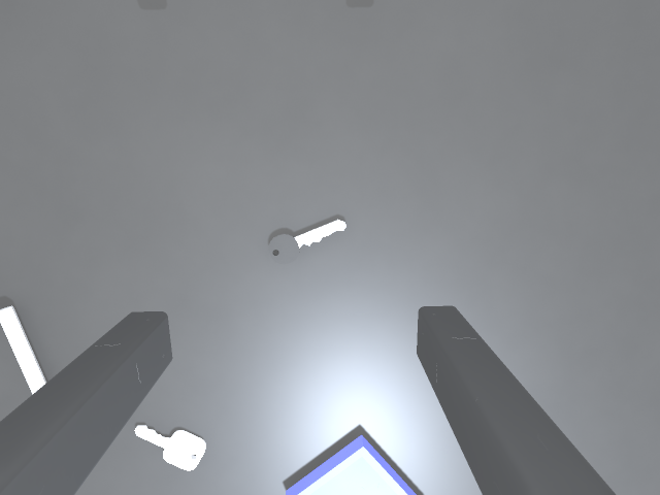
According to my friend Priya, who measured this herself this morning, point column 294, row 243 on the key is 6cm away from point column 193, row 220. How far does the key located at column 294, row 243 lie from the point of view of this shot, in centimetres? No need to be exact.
23cm
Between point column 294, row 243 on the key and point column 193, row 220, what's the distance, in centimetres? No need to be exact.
6cm
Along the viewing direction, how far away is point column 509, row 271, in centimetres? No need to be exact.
24cm
